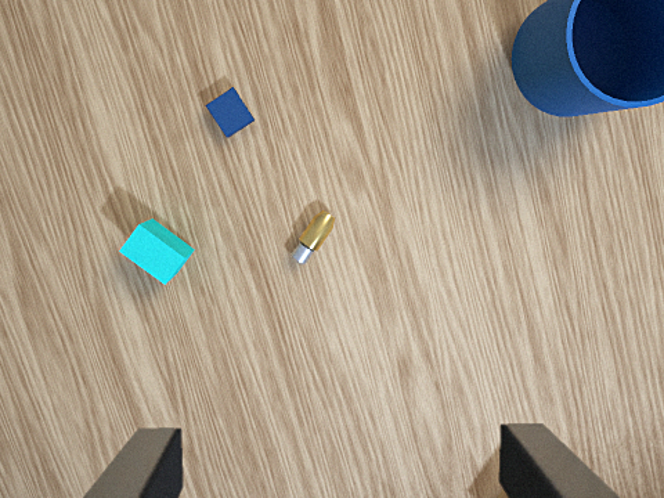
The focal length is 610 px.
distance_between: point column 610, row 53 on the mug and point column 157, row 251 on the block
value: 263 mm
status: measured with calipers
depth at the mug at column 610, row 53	329 mm
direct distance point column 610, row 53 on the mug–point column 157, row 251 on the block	263 mm
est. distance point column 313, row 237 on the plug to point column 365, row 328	64 mm
